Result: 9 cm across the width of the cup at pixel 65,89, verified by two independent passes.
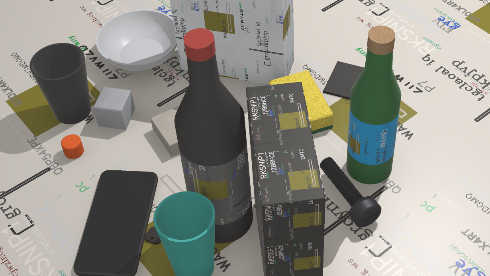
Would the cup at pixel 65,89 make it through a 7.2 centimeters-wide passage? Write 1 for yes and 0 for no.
0

